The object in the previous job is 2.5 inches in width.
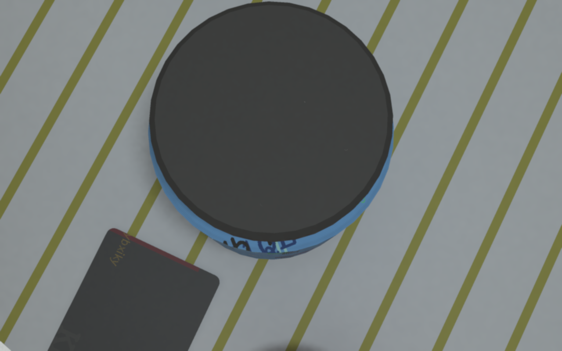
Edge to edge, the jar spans 3.1 inches.
